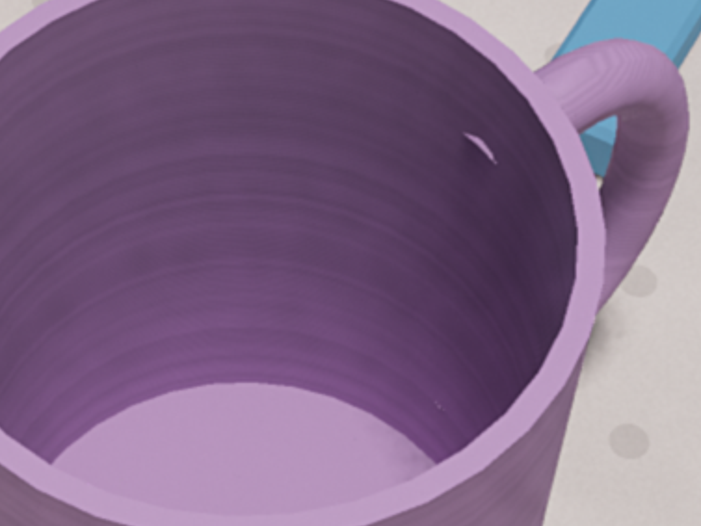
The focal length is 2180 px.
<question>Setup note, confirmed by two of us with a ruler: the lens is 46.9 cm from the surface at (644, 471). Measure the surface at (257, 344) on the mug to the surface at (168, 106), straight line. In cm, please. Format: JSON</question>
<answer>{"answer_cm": 8.4}</answer>
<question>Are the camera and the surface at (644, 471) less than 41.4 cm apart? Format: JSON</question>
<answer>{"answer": false}</answer>
